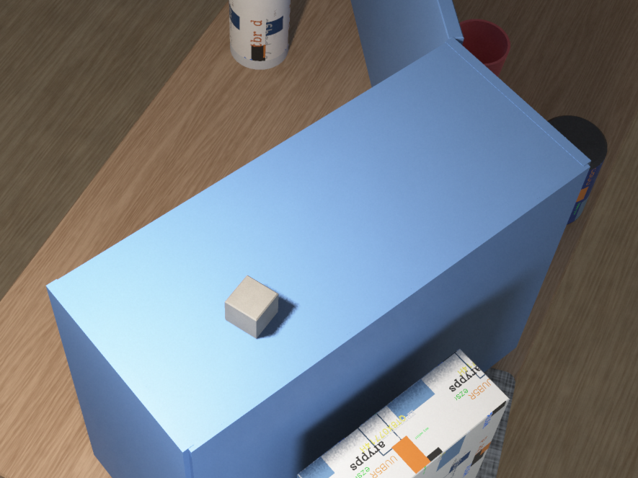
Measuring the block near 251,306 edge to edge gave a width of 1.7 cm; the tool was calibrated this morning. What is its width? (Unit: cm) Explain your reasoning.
True size = 1.7 cm (as stated)
So the width is 1.7 cm.
